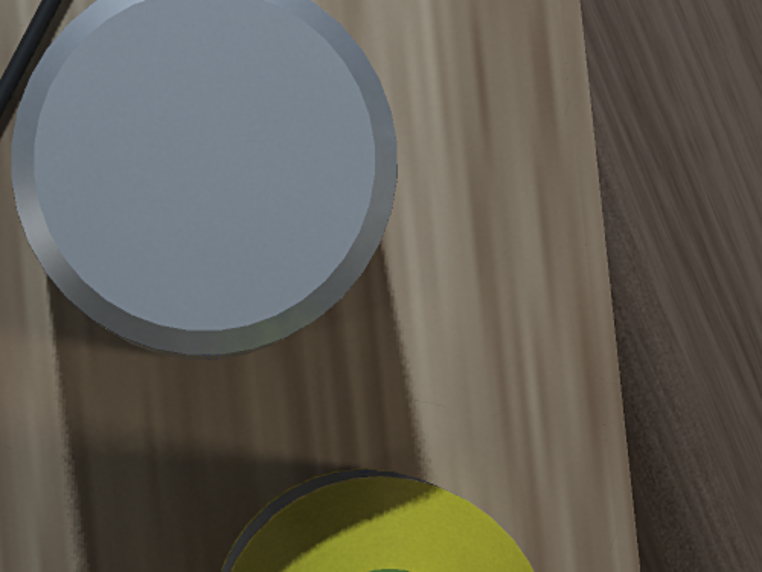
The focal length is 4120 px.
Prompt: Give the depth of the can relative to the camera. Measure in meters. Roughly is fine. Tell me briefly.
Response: About 0.7 m.

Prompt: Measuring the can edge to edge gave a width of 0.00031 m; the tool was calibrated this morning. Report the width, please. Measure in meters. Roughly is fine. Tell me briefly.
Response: It looks closer to 0.07 m, so I'd double-check that 0.00031 m.

